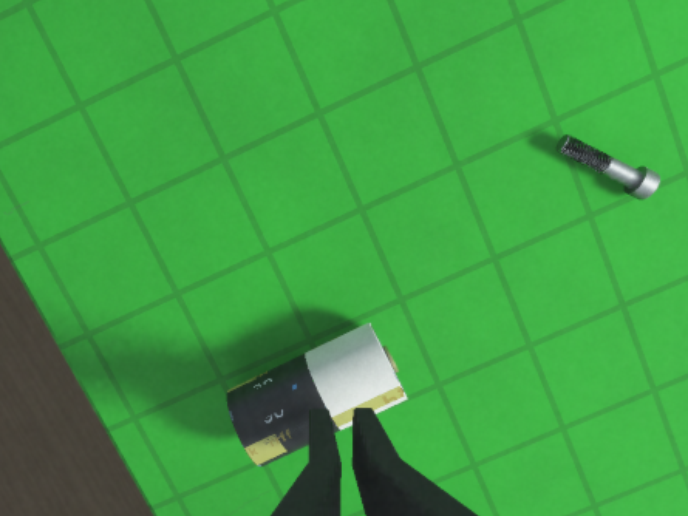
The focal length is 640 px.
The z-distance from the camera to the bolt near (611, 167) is 200 mm.
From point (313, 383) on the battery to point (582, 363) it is 94 mm.
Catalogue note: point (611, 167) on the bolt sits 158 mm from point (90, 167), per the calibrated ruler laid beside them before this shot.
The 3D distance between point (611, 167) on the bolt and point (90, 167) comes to 158 mm.
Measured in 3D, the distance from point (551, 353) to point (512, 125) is 76 mm.
